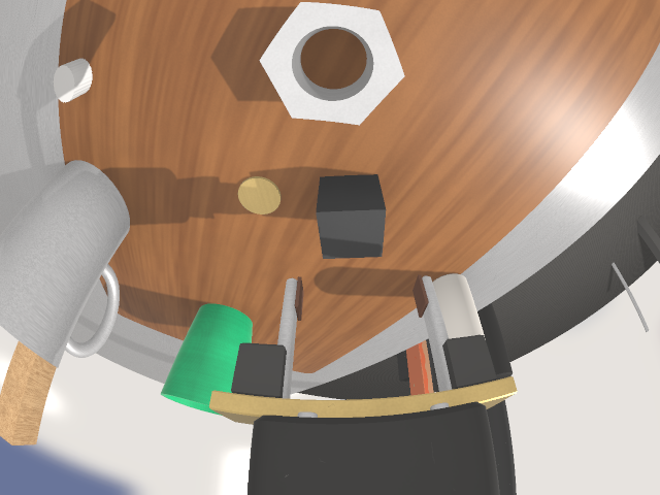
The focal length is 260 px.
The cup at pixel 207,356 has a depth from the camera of 16.4 cm.
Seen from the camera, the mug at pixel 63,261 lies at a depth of 7.9 cm.
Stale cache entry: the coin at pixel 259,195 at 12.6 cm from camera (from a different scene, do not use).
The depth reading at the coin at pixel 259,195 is 12.1 cm.
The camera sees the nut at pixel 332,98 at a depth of 7.5 cm.
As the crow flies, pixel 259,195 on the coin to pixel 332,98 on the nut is 6.3 cm.
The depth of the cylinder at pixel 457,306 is 14.5 cm.
